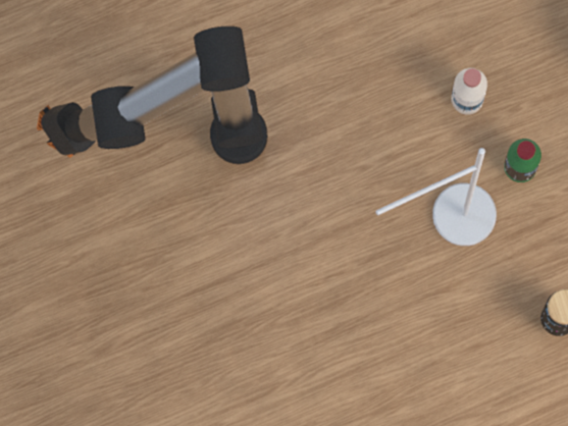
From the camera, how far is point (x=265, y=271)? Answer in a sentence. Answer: The distance from the camera to point (x=265, y=271) is 4.3 metres.
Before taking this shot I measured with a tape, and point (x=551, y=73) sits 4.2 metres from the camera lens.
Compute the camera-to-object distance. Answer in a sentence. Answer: Point (x=551, y=73) has a depth from the camera of 4.2 metres.
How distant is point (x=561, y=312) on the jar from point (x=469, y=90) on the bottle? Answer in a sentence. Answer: The straight-line distance between point (x=469, y=90) on the bottle and point (x=561, y=312) on the jar is 0.4 metres.
